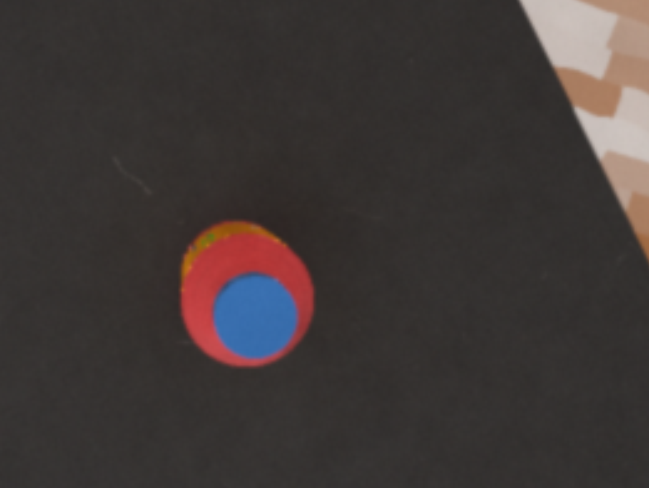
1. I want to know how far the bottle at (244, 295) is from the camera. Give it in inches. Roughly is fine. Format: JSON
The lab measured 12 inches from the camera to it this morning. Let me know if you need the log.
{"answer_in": 12}
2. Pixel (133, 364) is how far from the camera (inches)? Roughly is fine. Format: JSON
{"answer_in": 16}
